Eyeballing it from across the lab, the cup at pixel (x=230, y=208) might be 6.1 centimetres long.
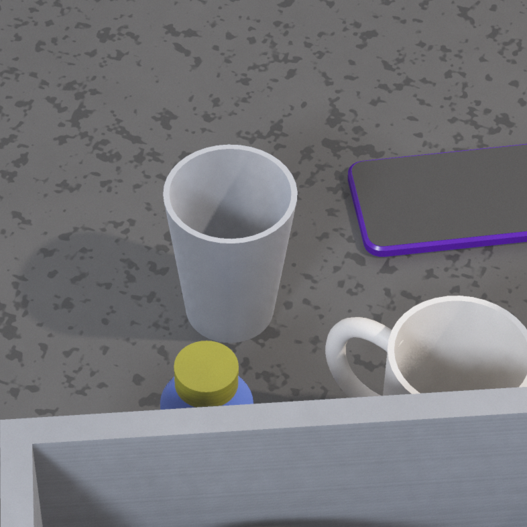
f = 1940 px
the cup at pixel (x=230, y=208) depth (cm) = 102.4
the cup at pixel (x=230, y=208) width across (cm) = 6.1
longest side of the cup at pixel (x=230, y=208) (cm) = 10.5
